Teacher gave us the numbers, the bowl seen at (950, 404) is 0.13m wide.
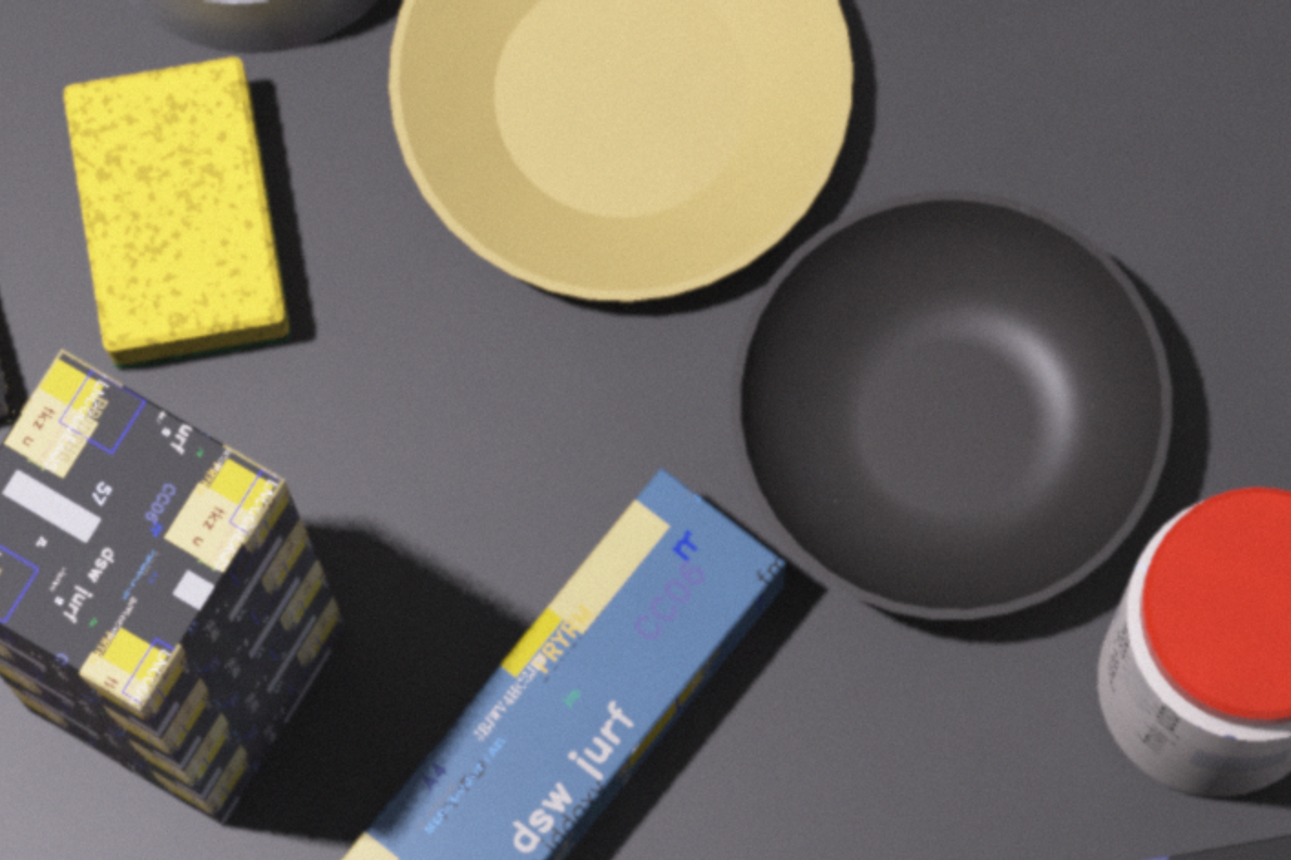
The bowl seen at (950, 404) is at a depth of 1.35m.
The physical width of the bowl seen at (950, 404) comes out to 0.13m.
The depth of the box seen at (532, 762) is 1.3m.
